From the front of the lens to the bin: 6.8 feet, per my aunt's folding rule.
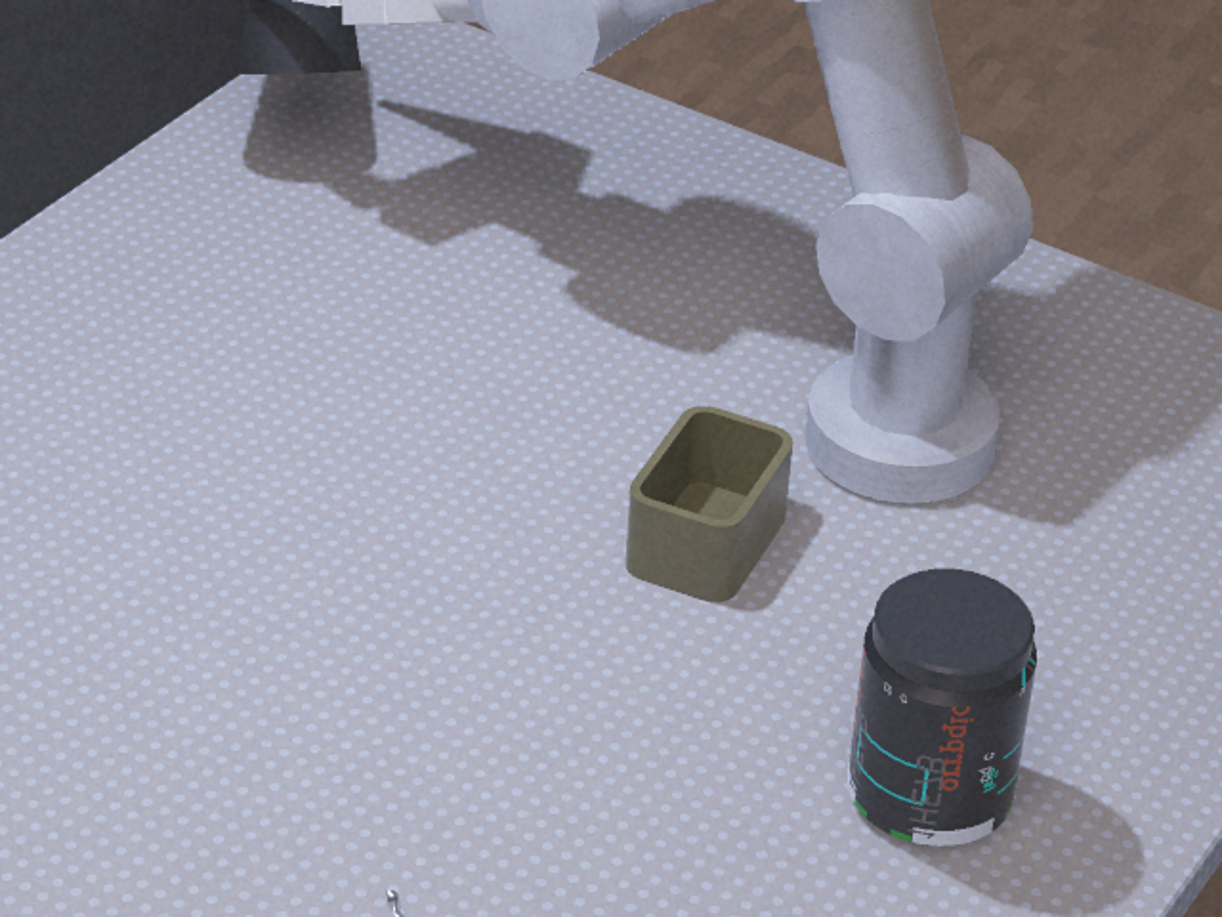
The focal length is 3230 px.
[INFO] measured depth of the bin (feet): 6.8
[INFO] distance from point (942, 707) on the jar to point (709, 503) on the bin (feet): 1.1
